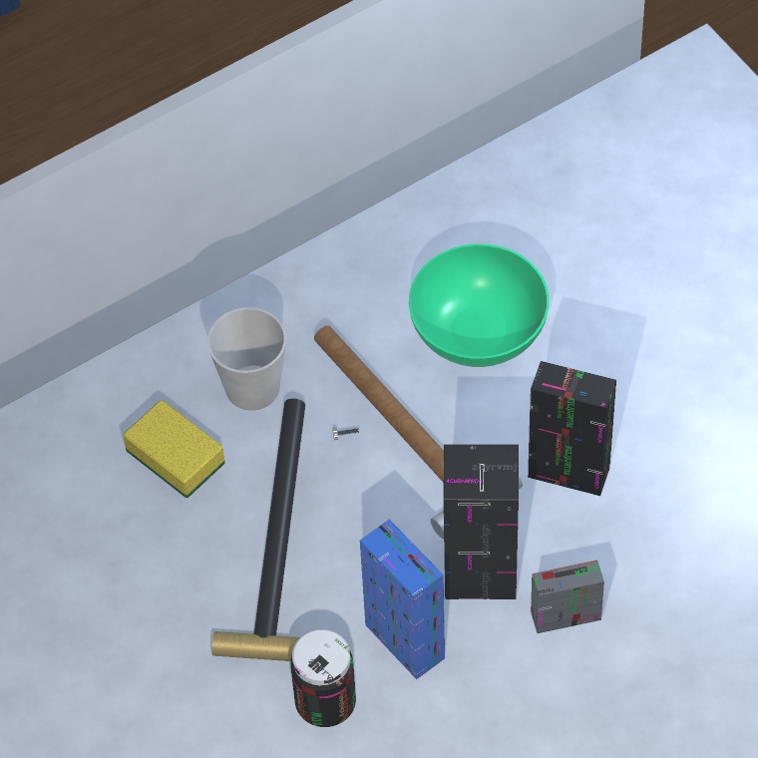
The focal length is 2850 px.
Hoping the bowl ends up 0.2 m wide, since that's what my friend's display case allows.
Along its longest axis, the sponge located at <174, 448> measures 0.11 m.
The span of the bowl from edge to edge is 0.16 m.
